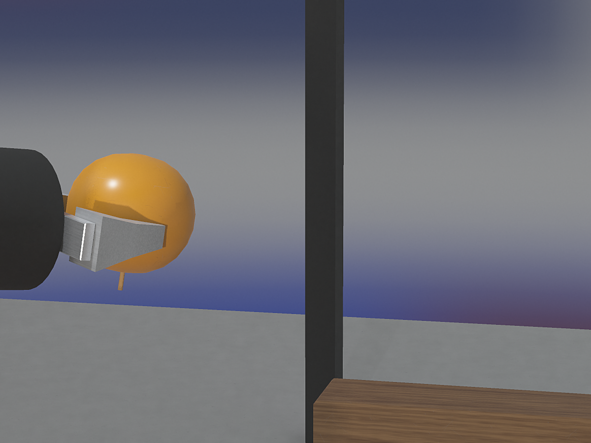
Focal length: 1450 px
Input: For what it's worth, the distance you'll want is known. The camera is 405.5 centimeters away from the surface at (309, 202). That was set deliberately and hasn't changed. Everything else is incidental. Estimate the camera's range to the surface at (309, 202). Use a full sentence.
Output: The camera sees the surface at (309, 202) at a depth of 405.5 centimeters.
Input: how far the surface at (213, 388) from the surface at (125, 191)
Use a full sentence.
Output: The straight-line distance between the surface at (213, 388) and the surface at (125, 191) is 395.7 centimeters.
